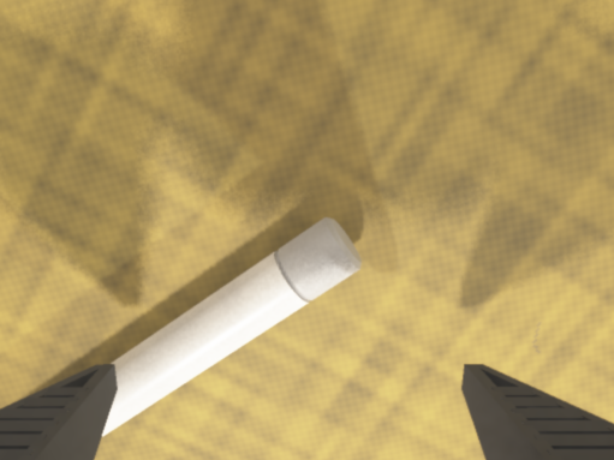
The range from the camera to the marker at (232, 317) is 11.1 cm.
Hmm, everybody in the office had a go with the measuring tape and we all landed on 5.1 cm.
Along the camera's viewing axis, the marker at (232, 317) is 5.1 cm out.
